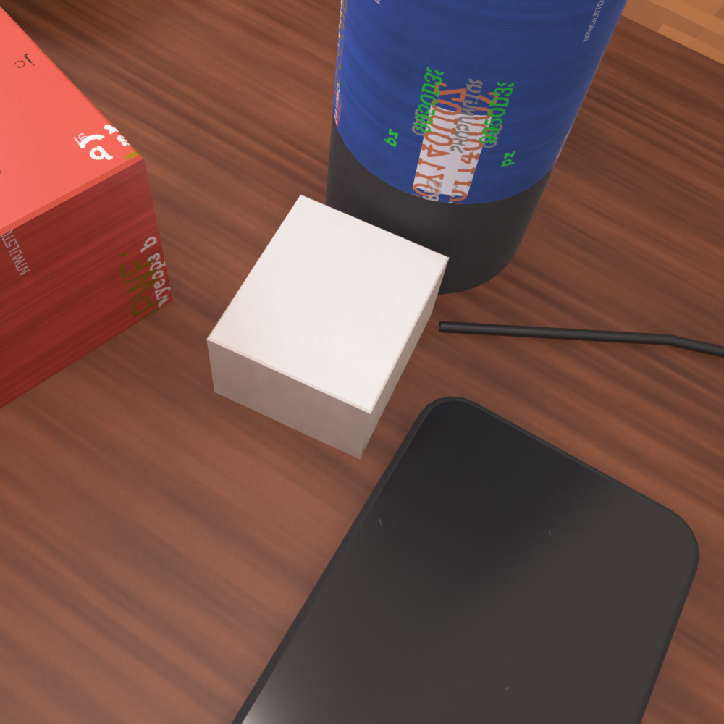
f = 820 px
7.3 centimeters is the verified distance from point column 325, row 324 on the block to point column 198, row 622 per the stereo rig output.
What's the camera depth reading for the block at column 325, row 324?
~19.1 centimeters
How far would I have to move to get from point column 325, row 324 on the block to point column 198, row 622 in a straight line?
7.3 centimeters
